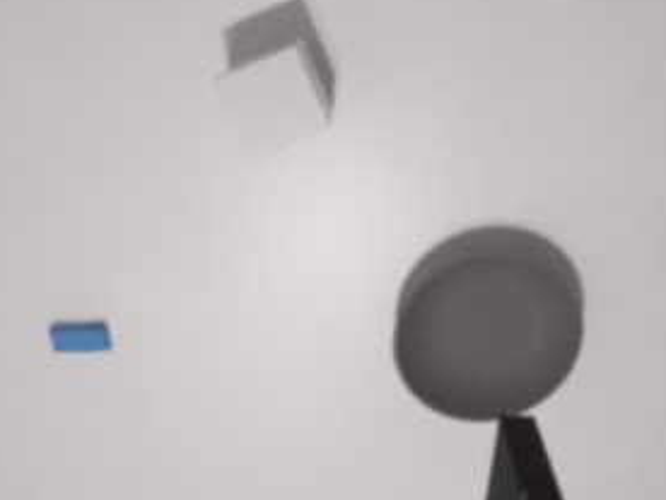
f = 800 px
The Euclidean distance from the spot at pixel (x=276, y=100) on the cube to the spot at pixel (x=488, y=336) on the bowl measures 20 cm.
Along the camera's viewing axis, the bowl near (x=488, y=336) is 48.3 cm out.
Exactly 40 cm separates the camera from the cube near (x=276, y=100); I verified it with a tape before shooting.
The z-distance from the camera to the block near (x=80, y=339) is 49.6 cm.
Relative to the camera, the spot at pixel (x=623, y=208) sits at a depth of 46.3 cm.
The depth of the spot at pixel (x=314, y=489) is 54 cm.
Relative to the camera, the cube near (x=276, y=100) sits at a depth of 40 cm.
